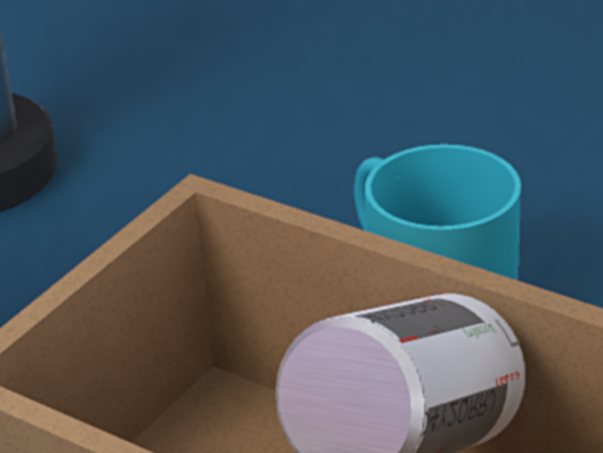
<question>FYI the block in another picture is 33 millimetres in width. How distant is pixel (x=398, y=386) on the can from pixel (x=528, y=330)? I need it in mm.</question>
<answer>The distance is about 113 mm.</answer>
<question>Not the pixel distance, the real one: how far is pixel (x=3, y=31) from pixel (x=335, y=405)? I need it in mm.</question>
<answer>I'd say 659 mm.</answer>
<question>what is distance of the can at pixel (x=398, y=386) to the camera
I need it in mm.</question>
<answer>Estimated at 762 mm.</answer>
